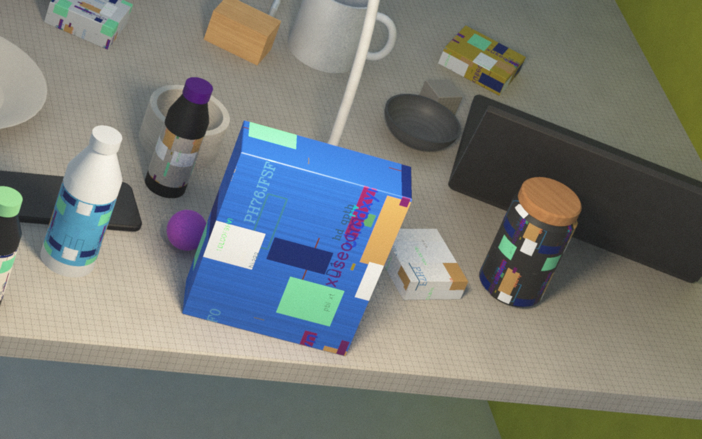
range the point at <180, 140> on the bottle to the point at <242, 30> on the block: 0.3 meters
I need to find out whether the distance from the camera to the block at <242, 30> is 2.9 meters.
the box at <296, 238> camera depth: 2.2 meters
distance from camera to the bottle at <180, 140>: 2.4 meters
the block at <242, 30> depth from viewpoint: 2.7 meters
